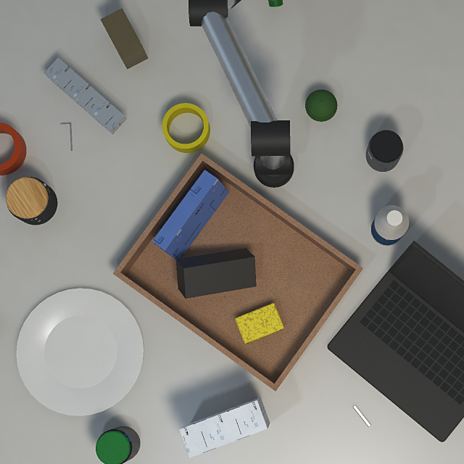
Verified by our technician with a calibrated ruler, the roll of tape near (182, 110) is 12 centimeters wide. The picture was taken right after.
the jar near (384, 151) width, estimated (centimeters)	9
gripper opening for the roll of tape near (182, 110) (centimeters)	12
